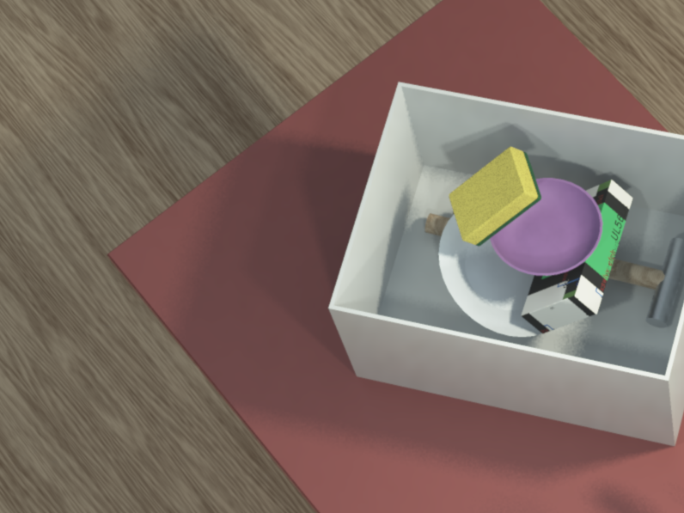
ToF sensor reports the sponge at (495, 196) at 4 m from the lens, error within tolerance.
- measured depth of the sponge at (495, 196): 4 m
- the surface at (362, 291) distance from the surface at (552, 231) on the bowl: 0.3 m
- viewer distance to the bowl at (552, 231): 4.1 m
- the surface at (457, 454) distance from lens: 4.1 m
